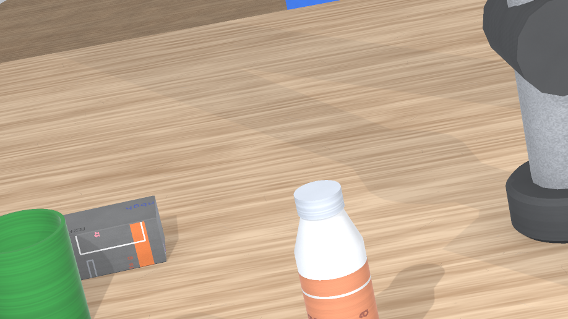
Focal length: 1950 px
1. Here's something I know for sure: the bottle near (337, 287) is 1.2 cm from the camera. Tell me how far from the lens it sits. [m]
Roughly 1.22 m. The 1.2 cm figure must have the wrong number or unit.
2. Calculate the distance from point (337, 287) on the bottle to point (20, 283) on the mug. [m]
0.25 m
